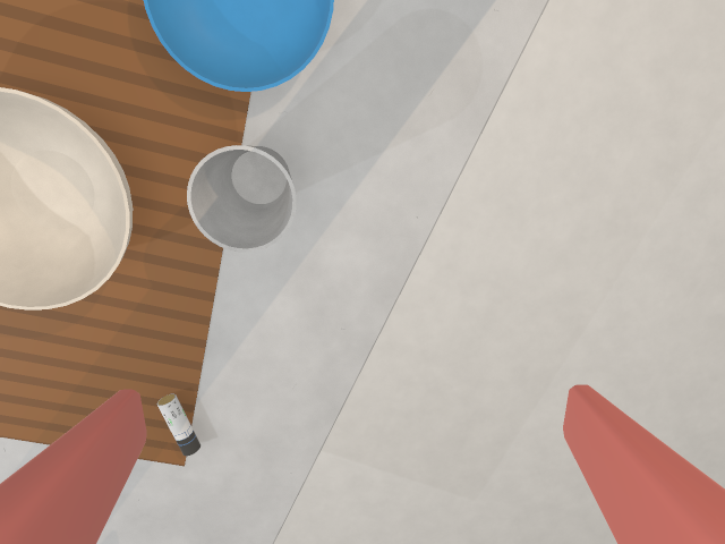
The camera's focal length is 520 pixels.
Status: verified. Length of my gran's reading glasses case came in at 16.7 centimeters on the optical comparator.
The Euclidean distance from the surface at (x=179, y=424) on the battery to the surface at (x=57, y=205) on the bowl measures 25.7 centimeters.
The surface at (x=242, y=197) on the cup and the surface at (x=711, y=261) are 119 centimeters apart.
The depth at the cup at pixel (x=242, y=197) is 50.3 centimeters.
